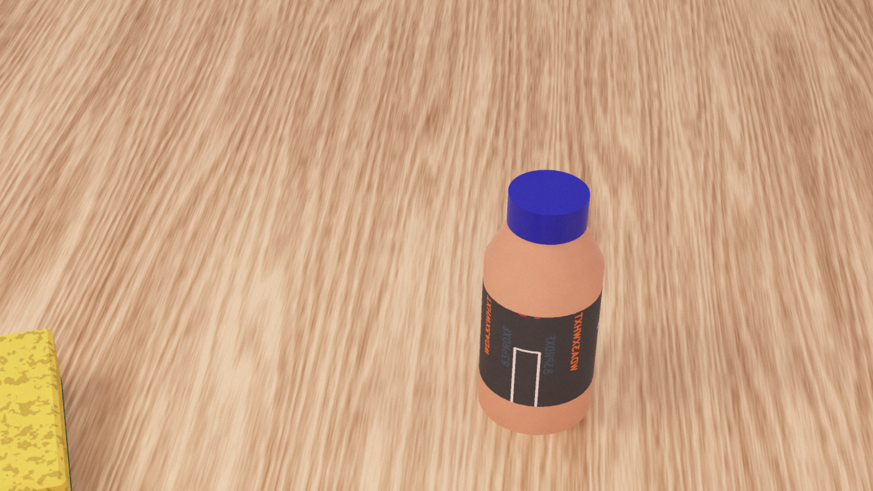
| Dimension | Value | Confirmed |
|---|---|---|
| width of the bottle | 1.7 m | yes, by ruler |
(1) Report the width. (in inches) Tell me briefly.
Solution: 1.7 m can't be right. It looks like about 1.7 inches.
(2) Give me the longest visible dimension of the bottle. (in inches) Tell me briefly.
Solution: About 4.2 inches, I think.
